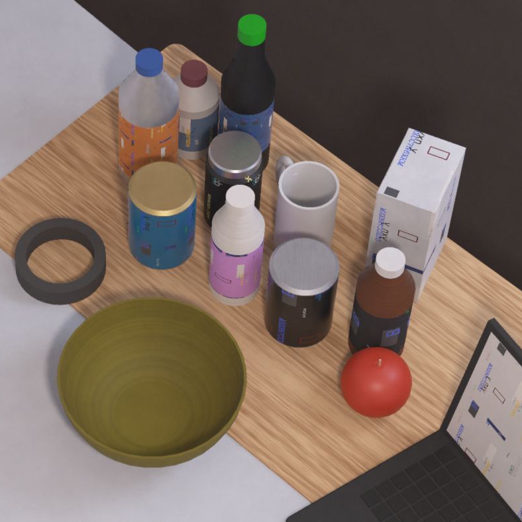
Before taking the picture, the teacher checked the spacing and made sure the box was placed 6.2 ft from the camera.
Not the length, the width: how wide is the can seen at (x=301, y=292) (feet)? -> 0.2 ft.
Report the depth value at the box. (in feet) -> 6.2 ft.
